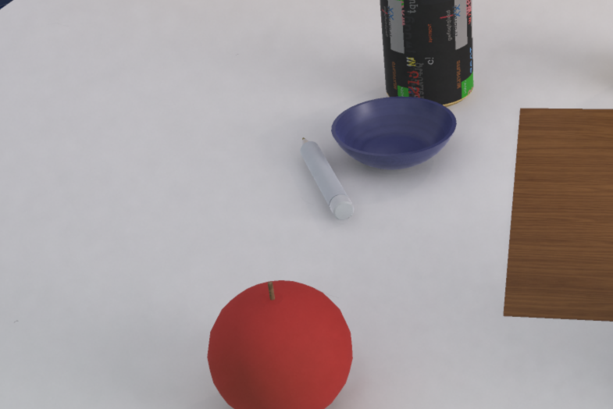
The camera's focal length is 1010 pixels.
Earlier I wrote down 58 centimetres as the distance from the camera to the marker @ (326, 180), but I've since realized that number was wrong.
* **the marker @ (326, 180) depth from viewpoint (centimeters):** 71.8
